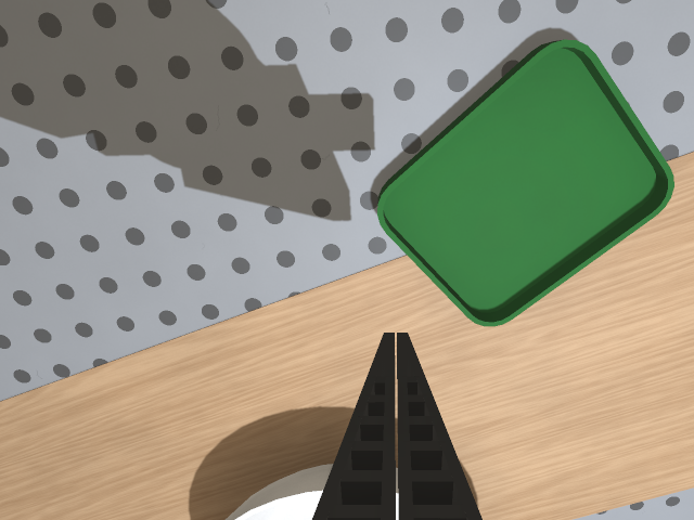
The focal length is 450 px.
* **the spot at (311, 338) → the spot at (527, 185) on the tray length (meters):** 0.13
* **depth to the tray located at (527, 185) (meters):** 0.19
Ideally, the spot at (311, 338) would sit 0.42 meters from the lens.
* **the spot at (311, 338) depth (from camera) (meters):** 0.23
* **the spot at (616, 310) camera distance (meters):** 0.21
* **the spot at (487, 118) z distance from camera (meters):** 0.18
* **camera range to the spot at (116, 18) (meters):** 0.18
